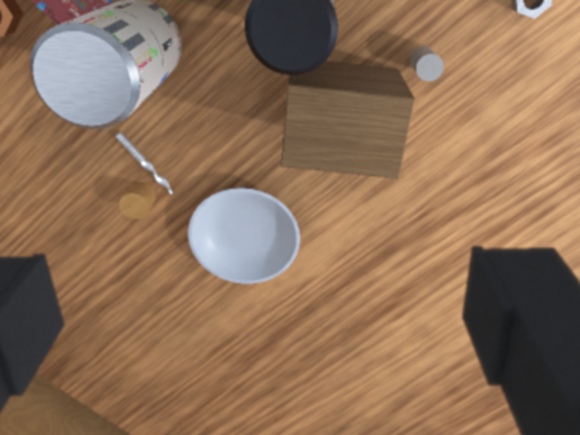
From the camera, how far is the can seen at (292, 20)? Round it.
The depth is 11 in.

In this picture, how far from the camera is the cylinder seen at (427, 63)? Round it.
Somewhere near 16 in.

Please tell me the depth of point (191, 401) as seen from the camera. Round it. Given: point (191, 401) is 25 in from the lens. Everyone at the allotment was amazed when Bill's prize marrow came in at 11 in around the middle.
25 in, going by the figure you gave.

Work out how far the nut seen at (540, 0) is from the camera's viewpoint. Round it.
The depth is 16 in.

